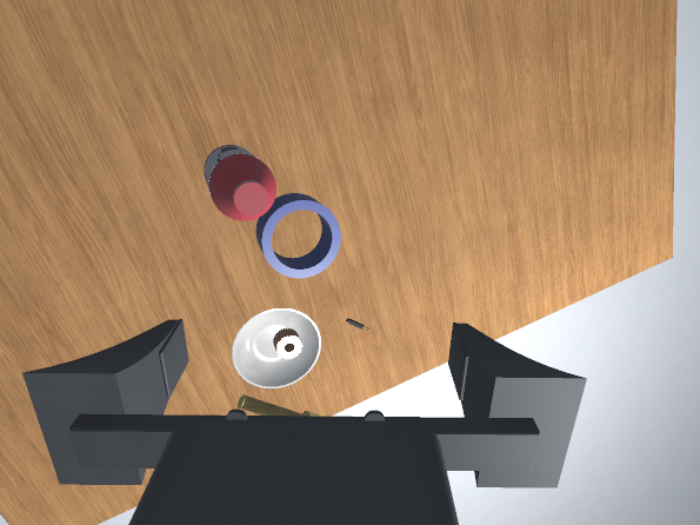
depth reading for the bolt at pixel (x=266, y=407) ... 668 mm
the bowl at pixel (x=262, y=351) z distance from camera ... 660 mm
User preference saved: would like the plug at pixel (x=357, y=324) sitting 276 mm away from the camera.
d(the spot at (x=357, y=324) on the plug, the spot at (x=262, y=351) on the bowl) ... 140 mm
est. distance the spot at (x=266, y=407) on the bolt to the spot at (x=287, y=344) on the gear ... 95 mm
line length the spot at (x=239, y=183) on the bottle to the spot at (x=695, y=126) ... 1859 mm
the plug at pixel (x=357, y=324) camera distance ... 692 mm
